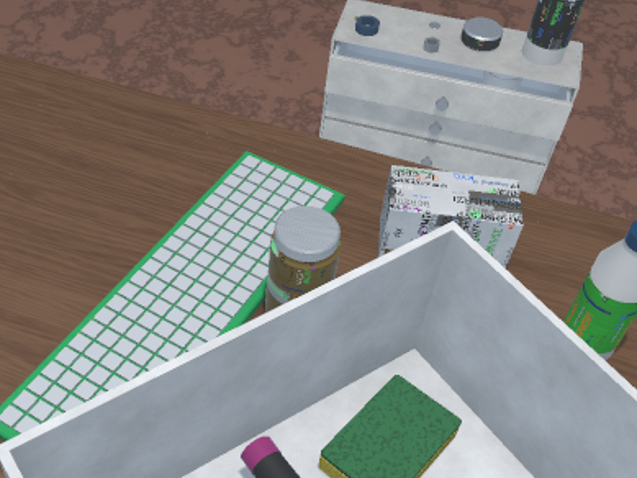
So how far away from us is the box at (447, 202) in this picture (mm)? The box at (447, 202) sits about 869 mm away.
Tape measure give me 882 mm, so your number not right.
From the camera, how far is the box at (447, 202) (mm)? No need to estimate: it's 882 mm.
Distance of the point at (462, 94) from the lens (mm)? That's 1878 mm.
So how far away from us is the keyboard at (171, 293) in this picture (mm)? 843 mm from the camera.
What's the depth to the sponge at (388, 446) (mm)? It's 736 mm away.
